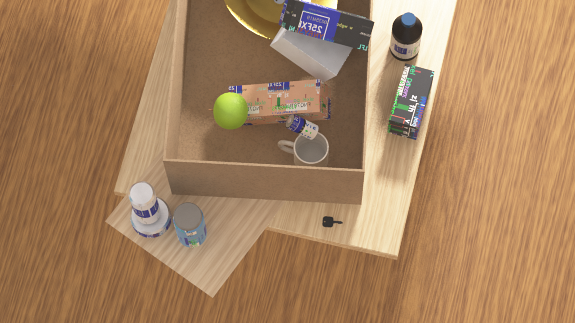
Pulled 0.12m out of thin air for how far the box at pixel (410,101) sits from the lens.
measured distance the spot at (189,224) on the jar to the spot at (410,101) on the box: 0.54m.
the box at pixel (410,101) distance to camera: 3.37m.
